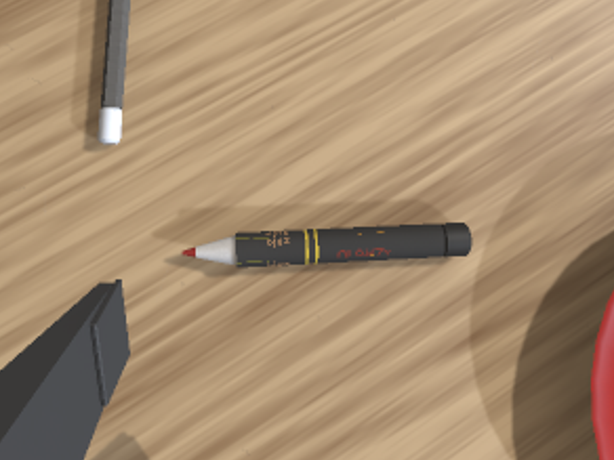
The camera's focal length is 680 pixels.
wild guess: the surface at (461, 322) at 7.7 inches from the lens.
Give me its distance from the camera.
9.9 inches
